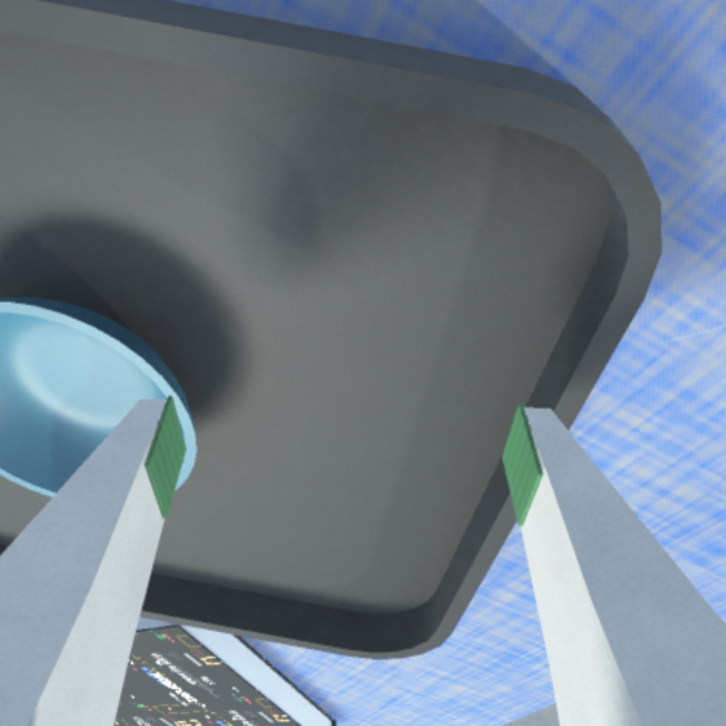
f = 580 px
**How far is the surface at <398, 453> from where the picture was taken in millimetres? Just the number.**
182

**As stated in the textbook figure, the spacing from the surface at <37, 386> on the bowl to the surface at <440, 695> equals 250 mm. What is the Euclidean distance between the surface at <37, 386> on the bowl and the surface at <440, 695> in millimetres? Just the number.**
250

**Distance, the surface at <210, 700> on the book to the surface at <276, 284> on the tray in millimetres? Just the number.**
251

